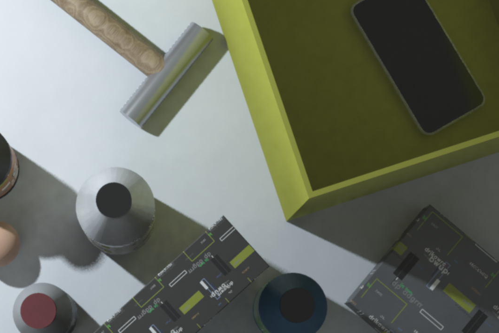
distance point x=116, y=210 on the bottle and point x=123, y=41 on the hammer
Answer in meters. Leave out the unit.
0.23
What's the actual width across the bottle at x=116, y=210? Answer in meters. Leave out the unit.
0.07
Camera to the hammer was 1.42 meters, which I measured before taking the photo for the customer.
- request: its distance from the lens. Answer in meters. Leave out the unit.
1.42
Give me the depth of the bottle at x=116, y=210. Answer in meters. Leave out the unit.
1.25
